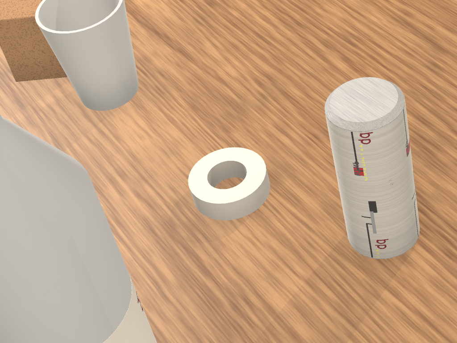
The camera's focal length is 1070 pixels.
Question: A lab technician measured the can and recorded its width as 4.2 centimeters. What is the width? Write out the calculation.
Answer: True span = 4.2 cm (from the question)
There's nothing to calculate: the width is 4.2 cm.
